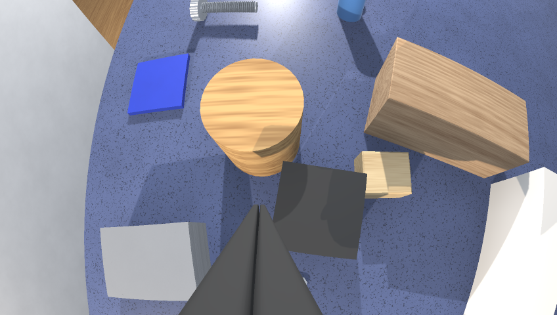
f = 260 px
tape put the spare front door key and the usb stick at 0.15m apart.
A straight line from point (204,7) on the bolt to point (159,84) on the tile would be 0.09m long.
